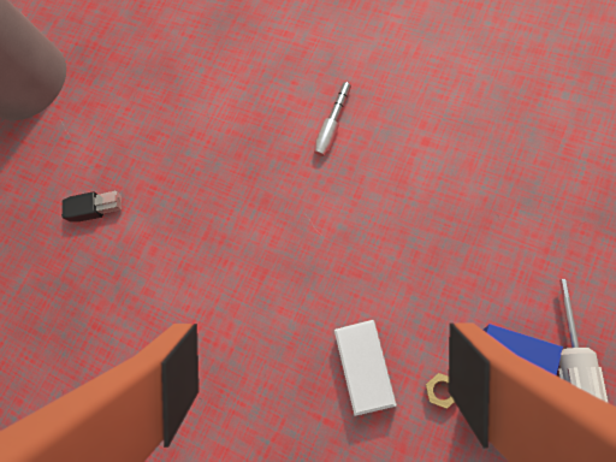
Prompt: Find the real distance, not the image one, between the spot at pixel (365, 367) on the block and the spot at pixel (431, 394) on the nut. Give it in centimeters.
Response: 3.8

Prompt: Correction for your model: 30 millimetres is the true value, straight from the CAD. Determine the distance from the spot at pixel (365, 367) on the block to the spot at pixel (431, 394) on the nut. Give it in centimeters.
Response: 3

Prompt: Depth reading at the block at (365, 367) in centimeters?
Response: 22.9

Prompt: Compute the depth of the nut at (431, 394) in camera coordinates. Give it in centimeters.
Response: 22.7

